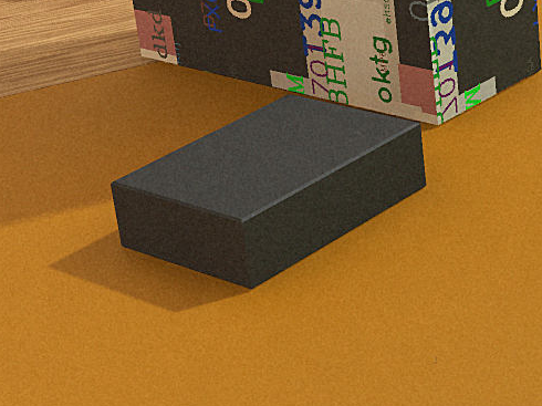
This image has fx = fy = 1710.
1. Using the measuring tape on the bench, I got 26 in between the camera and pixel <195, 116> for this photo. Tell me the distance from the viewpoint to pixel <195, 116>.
26 in.
